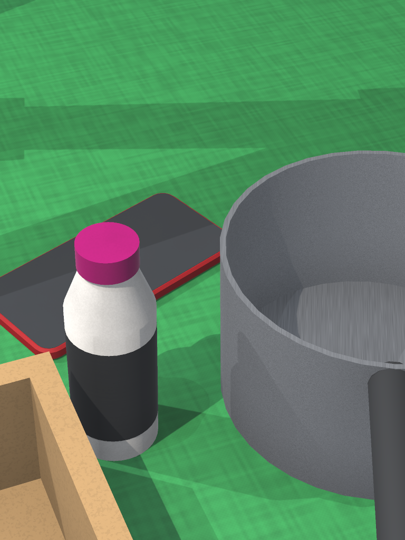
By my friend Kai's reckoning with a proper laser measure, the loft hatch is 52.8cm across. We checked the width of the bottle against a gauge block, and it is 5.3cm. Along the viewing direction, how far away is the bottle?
70cm.

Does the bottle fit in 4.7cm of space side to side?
No.

